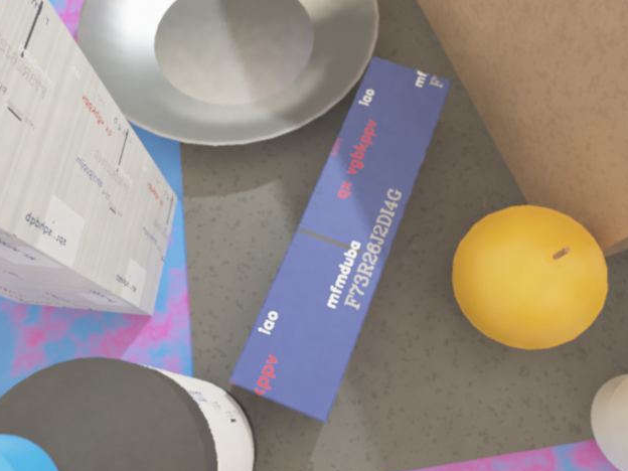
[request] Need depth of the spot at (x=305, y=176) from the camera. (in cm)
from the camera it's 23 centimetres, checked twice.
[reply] 23
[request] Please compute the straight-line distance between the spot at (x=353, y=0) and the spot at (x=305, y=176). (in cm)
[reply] 9.7
